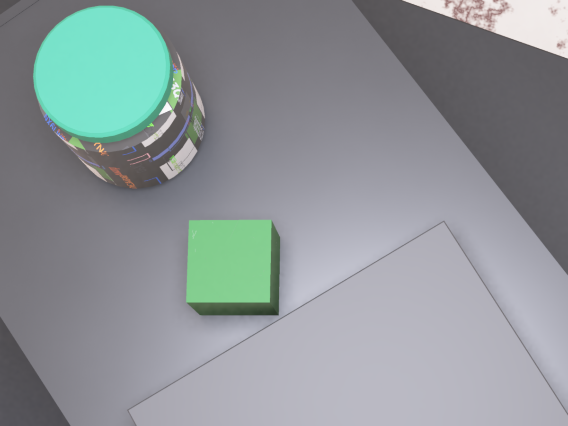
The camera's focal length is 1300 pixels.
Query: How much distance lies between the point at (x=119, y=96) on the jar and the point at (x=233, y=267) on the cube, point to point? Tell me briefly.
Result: Somewhere around 12.2 cm.
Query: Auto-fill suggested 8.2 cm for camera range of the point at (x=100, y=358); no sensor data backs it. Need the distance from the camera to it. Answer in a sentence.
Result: The point at (x=100, y=358) sits about 82 cm away.
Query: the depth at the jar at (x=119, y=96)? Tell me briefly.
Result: Somewhere near 74.1 cm.
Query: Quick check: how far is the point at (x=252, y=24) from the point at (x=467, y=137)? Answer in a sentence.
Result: It's about 34 cm.
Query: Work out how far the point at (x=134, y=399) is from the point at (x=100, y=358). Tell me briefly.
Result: 3.5 cm
